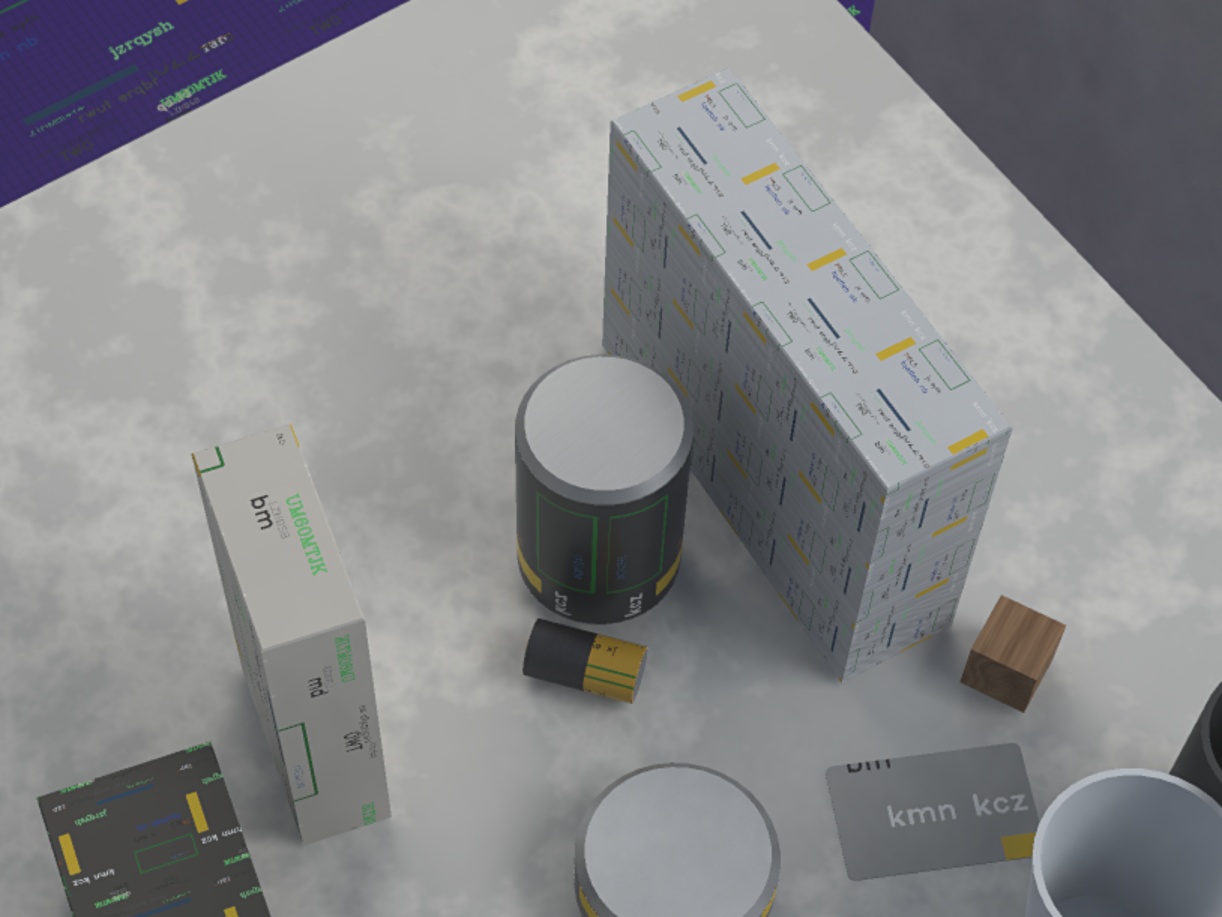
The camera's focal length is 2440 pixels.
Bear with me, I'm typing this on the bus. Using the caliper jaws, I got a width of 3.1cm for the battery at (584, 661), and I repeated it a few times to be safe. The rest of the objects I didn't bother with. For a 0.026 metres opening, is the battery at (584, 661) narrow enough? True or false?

false

